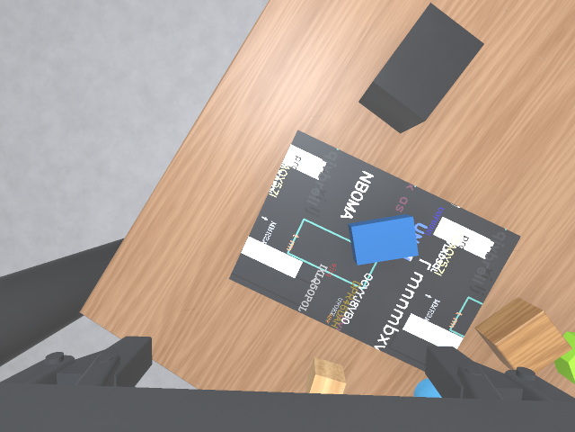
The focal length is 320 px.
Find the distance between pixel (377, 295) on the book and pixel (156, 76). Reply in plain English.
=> Close to 120.1cm.
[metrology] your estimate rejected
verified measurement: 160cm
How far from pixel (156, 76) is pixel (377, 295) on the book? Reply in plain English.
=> It comes to 160cm.
